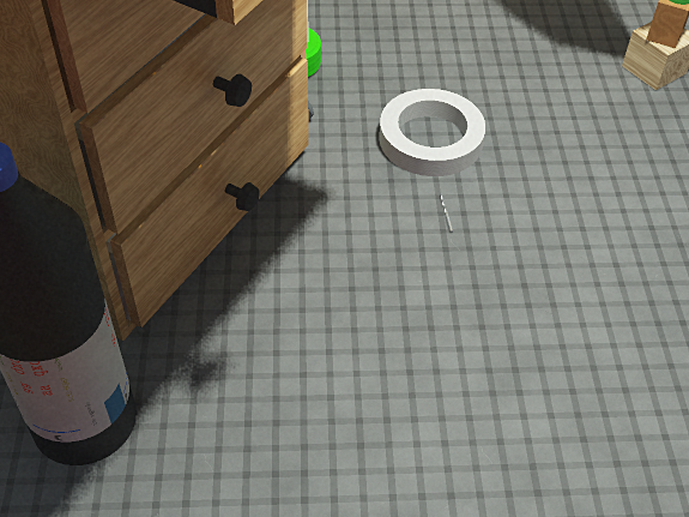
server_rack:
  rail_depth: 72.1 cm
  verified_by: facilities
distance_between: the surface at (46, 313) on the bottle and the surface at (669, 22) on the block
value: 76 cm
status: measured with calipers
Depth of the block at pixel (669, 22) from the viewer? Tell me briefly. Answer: 104.8 cm.
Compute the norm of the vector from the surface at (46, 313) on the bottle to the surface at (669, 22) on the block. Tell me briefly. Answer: Straight line: 76 cm.
